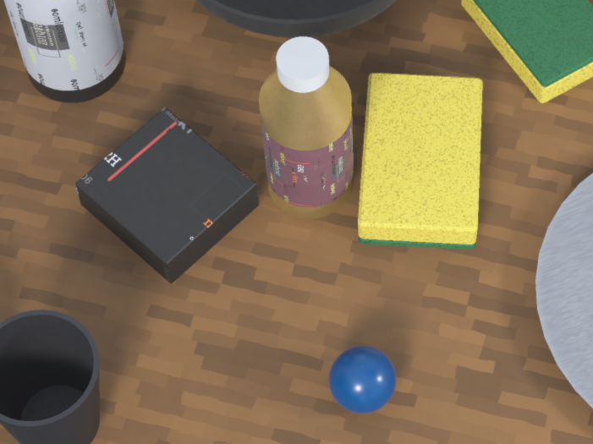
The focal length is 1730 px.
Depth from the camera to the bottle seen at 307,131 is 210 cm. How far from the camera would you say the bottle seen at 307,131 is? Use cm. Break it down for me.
Depth ≈ 210.0 cm (as stated)
Answer: 210.0 cm
